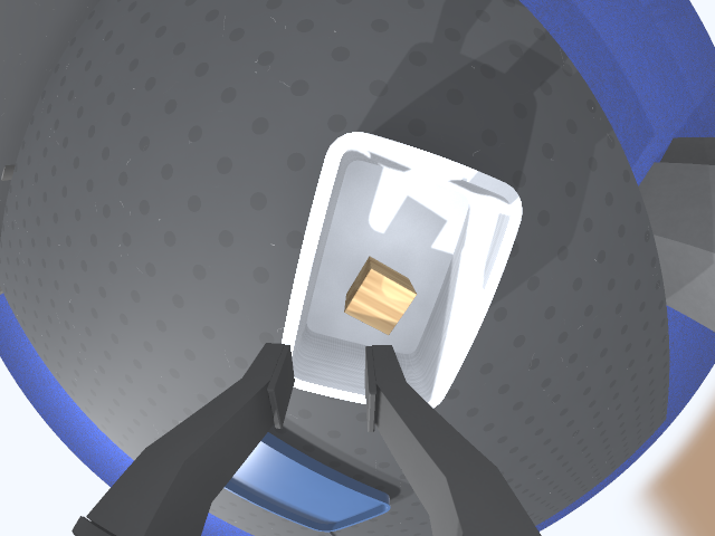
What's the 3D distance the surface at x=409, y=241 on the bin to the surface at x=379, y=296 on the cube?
about 4.3 cm
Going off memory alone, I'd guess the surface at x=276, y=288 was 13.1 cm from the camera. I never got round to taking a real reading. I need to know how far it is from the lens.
about 18.4 cm
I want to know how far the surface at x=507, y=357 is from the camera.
about 19.9 cm
